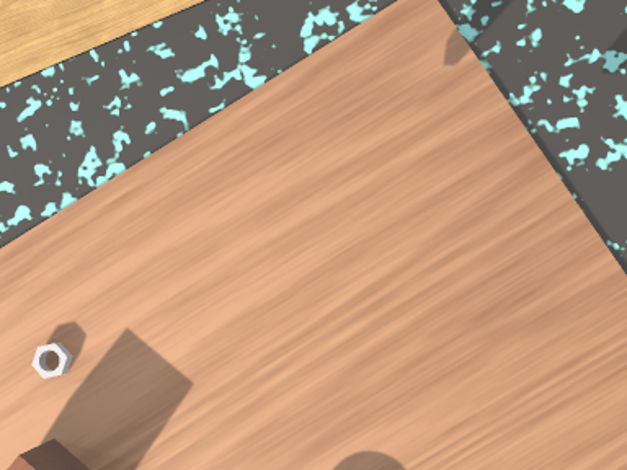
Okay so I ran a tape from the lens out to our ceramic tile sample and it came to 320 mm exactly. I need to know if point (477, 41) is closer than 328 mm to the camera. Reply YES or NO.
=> YES
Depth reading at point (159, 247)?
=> It's 250 mm away.
